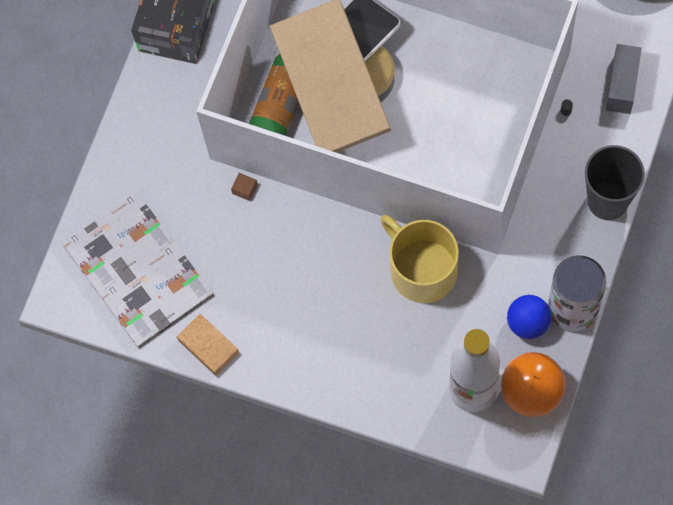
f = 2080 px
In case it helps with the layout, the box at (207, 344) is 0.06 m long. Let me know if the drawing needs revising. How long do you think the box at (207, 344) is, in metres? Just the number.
0.06

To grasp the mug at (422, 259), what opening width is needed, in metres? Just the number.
0.08

